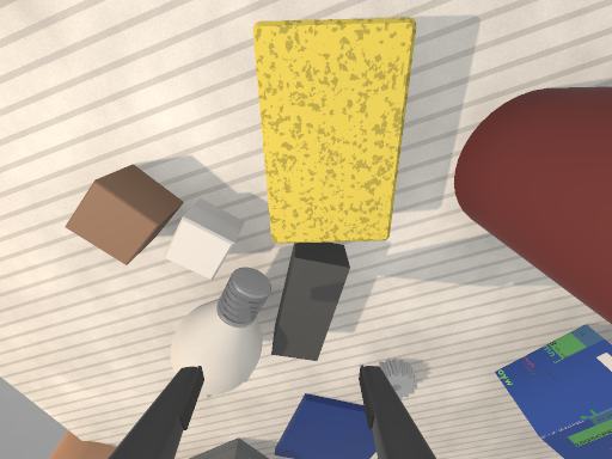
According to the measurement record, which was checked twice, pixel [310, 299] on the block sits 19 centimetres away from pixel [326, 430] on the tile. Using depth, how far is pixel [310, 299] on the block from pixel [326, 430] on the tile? 19 centimetres
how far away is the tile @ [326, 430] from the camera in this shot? roughly 27.5 centimetres
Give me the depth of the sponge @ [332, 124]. roughly 11.8 centimetres
